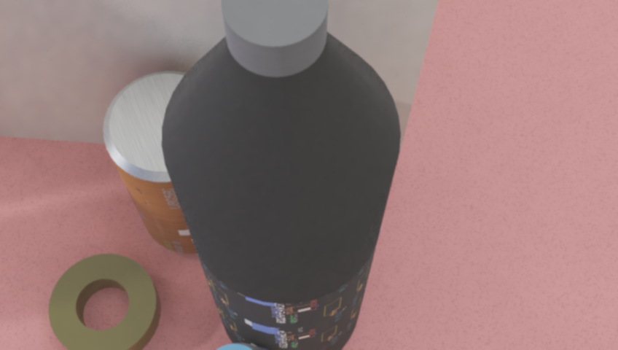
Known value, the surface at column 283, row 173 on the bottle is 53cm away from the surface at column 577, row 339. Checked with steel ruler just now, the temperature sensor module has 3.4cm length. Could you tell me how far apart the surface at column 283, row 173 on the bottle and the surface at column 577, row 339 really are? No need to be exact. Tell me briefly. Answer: It comes to 53cm.
